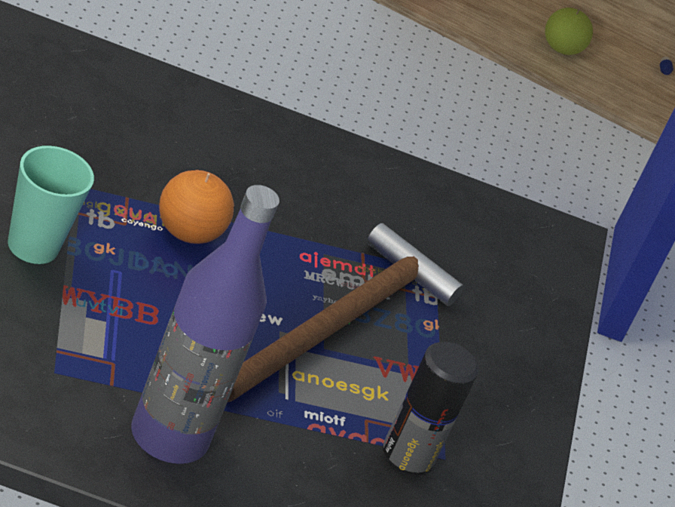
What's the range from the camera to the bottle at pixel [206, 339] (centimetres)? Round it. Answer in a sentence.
The bottle at pixel [206, 339] has a depth from the camera of 237 centimetres.
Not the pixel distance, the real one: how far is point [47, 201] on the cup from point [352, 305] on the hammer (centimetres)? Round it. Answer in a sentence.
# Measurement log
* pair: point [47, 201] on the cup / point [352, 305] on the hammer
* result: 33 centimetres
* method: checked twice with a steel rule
Taking depth into account, point [47, 201] on the cup and point [352, 305] on the hammer are 33 centimetres apart.
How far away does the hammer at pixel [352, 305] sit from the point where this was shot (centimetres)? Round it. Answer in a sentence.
In camera coordinates, the hammer at pixel [352, 305] has a depth of 264 centimetres.
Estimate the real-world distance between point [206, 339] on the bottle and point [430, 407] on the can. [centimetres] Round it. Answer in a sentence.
The 3D distance between point [206, 339] on the bottle and point [430, 407] on the can comes to 25 centimetres.
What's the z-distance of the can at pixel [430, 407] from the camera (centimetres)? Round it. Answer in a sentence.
The can at pixel [430, 407] is at a depth of 247 centimetres.
